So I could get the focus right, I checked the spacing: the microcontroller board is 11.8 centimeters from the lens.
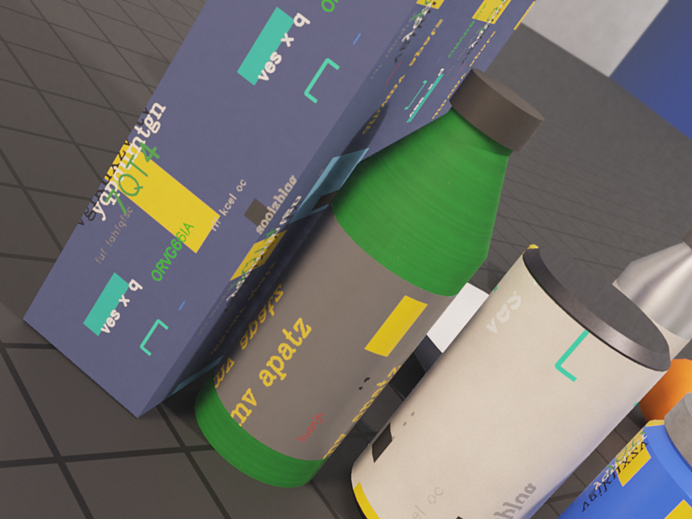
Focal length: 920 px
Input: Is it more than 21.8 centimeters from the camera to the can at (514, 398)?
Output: Yes.
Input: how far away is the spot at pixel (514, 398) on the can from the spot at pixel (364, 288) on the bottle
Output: 6.6 centimeters.
